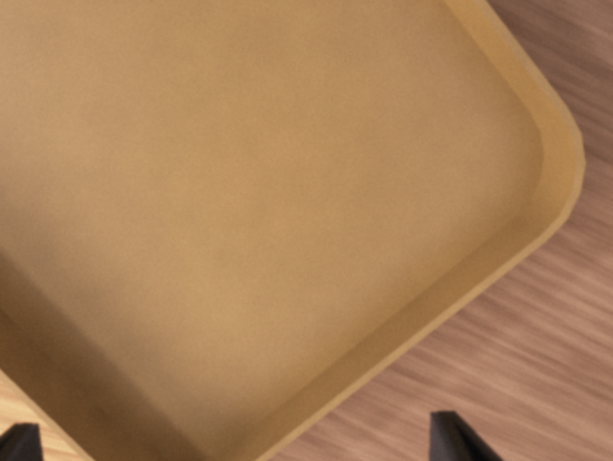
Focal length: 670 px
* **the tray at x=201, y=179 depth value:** 19.8 centimetres.
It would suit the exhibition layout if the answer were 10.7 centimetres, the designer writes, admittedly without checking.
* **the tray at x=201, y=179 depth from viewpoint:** 19.8 centimetres.
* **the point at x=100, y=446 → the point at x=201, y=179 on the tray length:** 8.5 centimetres.
